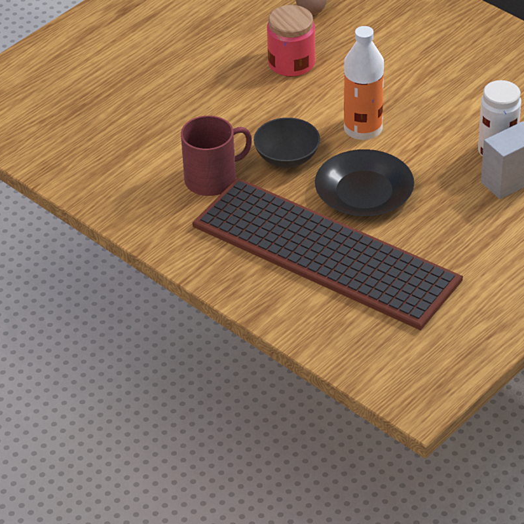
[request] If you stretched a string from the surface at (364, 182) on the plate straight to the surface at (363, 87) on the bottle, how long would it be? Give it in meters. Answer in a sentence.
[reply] A straight line from the surface at (364, 182) on the plate to the surface at (363, 87) on the bottle would be 0.16 m long.
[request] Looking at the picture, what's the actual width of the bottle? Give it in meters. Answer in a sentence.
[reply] In reality, the bottle is 0.06 m wide.
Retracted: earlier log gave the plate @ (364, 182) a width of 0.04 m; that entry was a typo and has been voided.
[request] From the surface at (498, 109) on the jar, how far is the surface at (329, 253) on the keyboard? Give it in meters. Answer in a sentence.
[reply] The 3D distance between the surface at (498, 109) on the jar and the surface at (329, 253) on the keyboard comes to 0.38 m.
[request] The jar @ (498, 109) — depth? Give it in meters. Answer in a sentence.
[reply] Relative to the camera, the jar @ (498, 109) sits at a depth of 3.17 m.
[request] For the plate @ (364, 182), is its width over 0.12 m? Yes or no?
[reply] Yes
